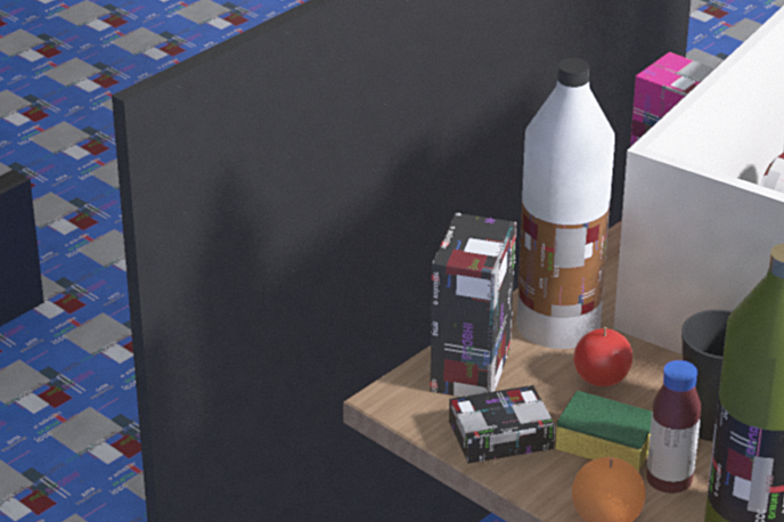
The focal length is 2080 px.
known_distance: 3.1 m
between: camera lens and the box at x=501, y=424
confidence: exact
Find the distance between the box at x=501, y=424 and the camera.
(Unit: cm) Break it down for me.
Depth = 310.0 cm, as given
There's nothing to calculate: the depth is 310.0 cm.
